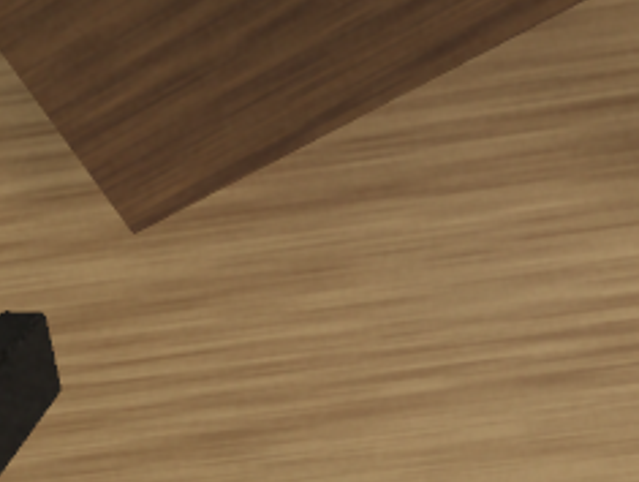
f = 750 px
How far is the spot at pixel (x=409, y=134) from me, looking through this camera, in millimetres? 139
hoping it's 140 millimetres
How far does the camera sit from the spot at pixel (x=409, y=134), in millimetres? 139
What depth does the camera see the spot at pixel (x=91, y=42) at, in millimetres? 114
